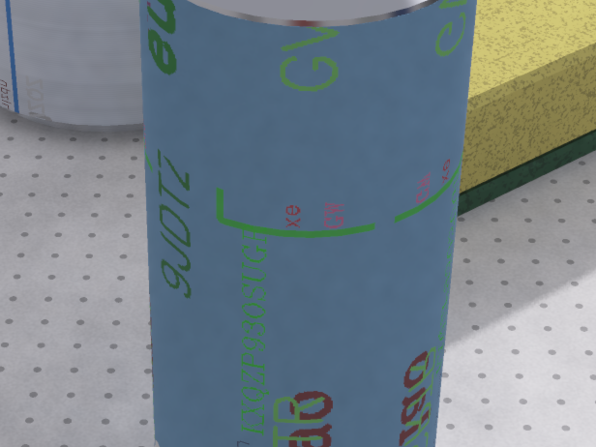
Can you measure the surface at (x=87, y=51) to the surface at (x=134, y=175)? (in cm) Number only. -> 3.3
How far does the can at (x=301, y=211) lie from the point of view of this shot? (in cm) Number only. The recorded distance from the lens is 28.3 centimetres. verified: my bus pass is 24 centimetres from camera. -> 28.3
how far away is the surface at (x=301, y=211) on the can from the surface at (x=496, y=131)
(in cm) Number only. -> 16
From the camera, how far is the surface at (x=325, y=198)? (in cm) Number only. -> 28.2
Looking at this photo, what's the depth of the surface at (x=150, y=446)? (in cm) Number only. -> 37.8
